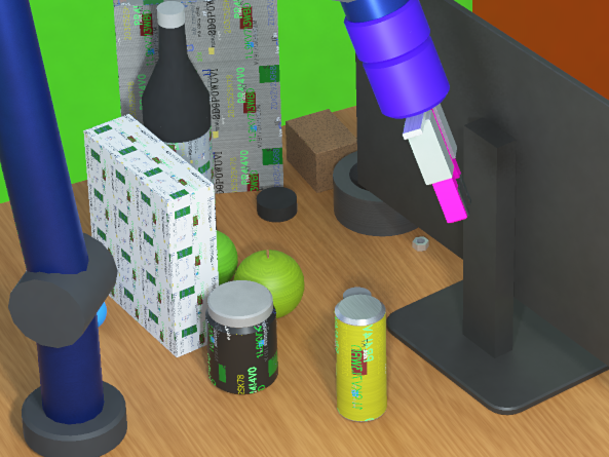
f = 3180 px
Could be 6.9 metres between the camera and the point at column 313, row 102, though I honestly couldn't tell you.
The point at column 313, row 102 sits 5.3 metres from the camera.
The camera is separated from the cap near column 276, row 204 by 3.7 metres.
